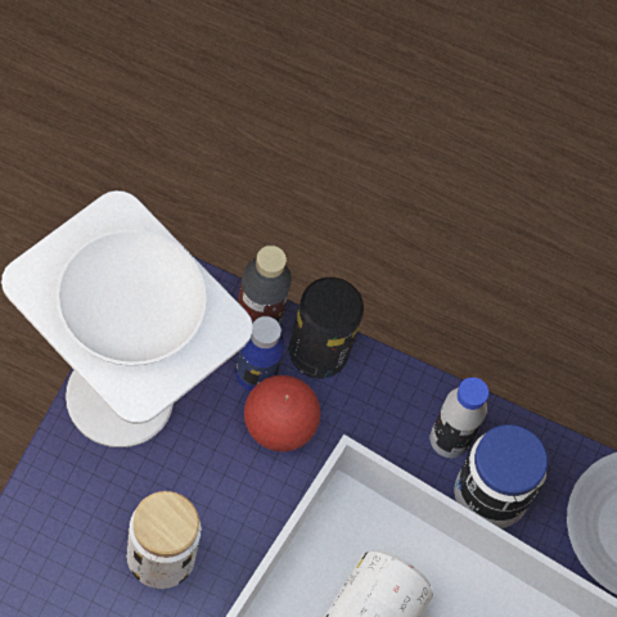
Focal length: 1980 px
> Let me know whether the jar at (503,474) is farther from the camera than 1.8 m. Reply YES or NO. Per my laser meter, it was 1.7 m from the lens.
NO
